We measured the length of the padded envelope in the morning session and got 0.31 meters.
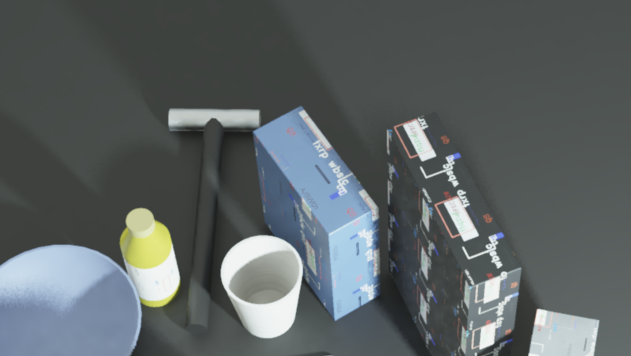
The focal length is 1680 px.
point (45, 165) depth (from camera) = 2.05 meters
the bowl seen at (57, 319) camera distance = 1.93 meters
